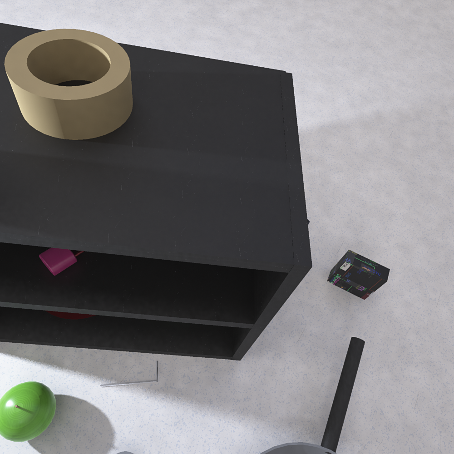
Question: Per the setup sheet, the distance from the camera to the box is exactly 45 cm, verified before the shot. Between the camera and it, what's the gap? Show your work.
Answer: Distance ≈ 45.0 cm (from the question)
Answer: 45.0 cm
